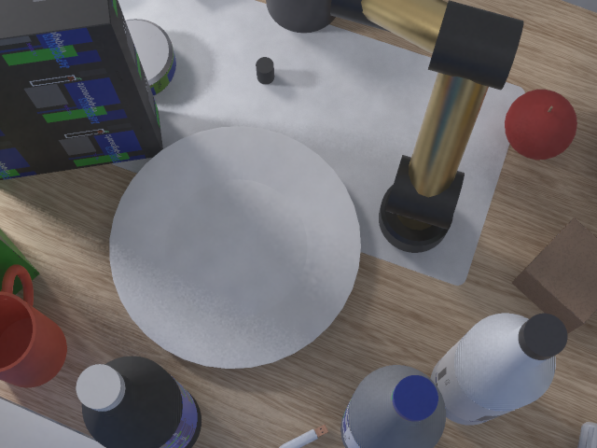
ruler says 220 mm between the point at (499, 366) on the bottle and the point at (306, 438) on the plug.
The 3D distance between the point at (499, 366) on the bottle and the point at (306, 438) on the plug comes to 220 mm.
